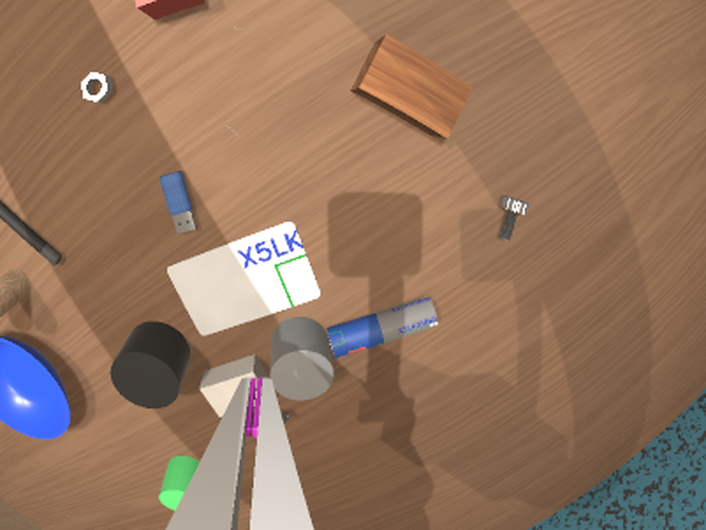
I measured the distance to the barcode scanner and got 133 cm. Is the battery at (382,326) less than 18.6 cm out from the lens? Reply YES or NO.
NO
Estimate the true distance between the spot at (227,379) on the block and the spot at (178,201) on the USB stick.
11.9 cm
